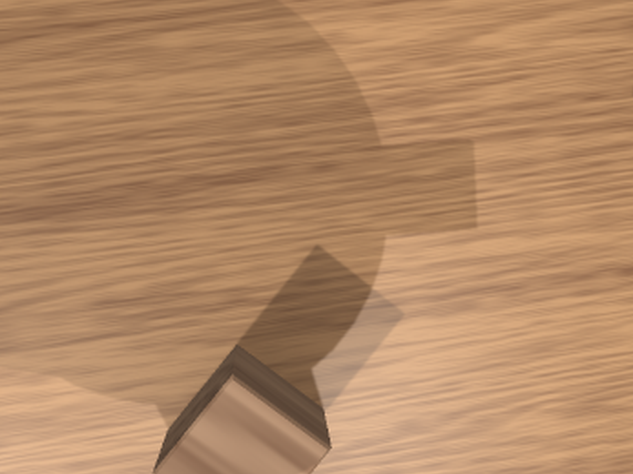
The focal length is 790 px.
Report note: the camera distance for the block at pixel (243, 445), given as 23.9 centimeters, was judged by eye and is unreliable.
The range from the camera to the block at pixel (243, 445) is 18.1 centimeters.
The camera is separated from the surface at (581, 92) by 20.5 centimeters.
